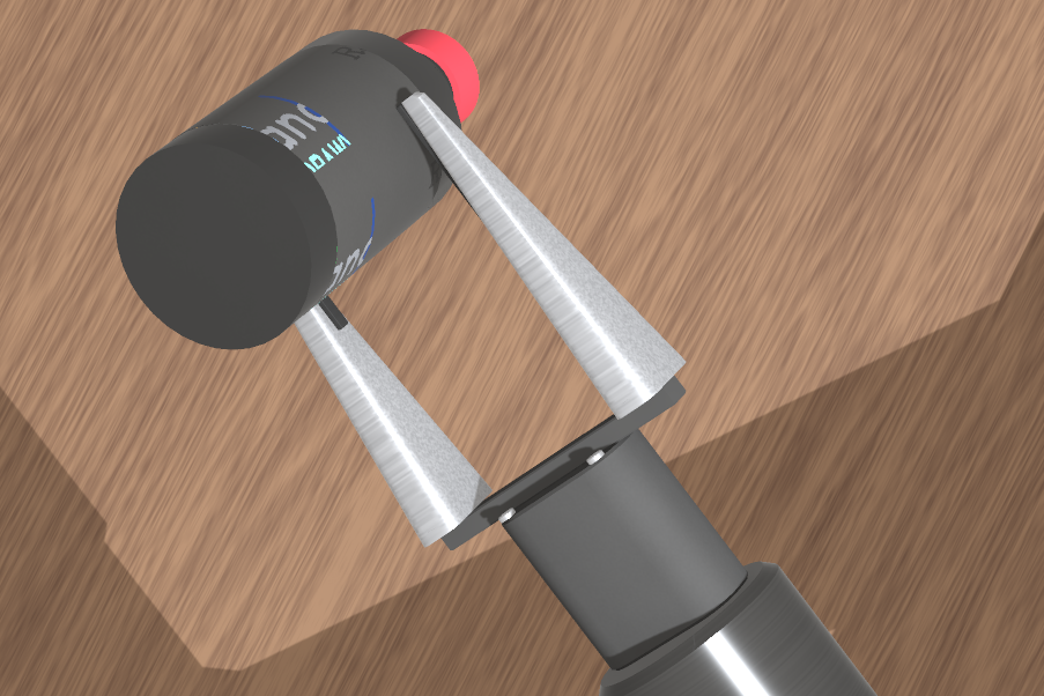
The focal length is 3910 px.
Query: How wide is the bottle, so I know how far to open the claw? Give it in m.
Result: 0.055
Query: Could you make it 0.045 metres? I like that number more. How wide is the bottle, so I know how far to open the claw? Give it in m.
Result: 0.055
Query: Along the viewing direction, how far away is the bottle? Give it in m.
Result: 0.983
